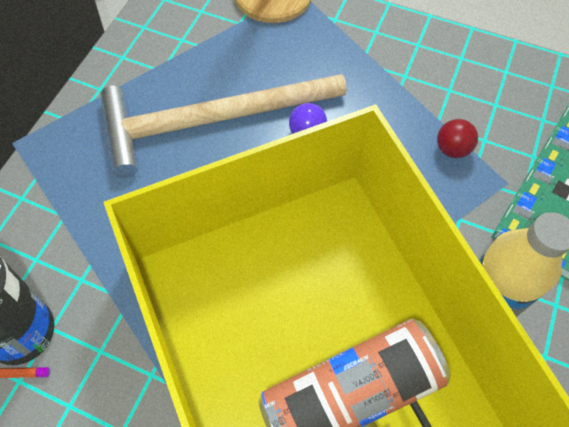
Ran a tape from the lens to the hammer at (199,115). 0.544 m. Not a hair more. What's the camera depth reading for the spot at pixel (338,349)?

The z-distance from the camera to the spot at pixel (338,349) is 0.463 m.

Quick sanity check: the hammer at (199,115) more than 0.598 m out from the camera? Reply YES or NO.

NO

